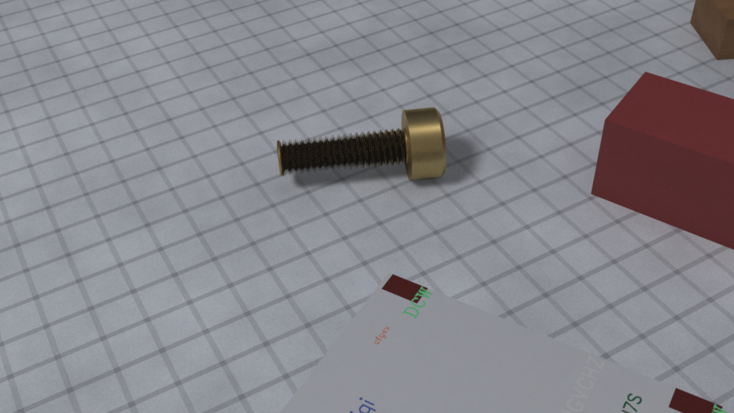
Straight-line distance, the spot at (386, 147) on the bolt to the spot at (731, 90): 7.1 inches.
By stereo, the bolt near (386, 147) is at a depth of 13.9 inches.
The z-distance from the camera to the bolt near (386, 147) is 13.9 inches.
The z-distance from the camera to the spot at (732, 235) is 12.8 inches.
